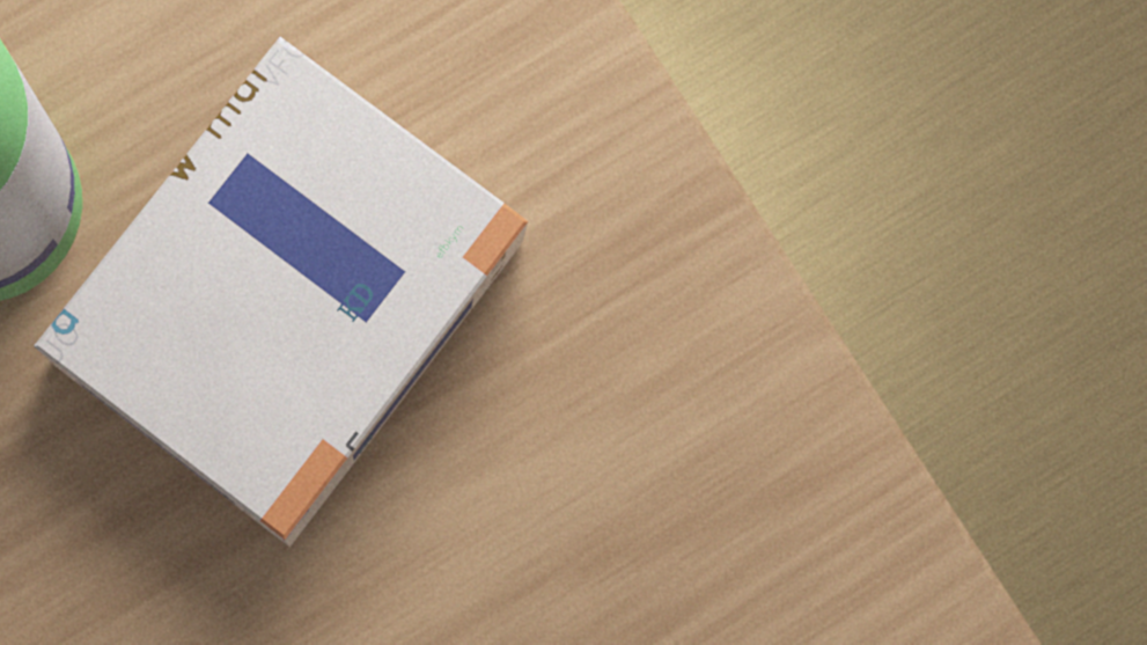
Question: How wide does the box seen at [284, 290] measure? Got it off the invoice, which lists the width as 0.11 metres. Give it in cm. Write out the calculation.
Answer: Physical size ≈ 11.0 cm (your figure)
Answer: 11.0 cm
